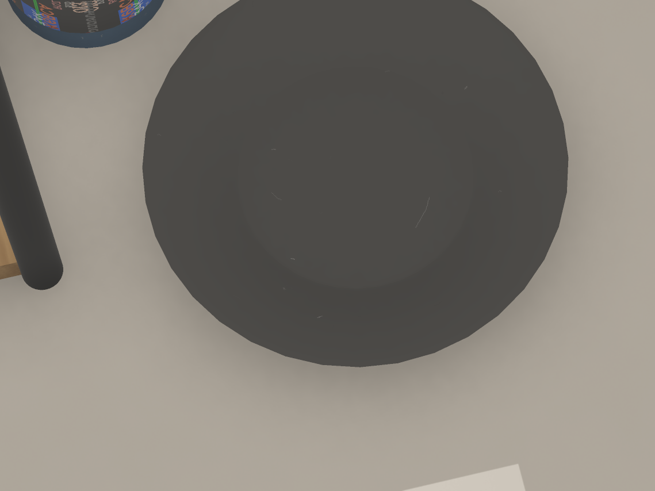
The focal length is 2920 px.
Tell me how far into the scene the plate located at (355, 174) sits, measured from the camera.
110cm

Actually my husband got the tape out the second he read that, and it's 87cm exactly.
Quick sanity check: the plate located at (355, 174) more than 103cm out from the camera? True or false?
False

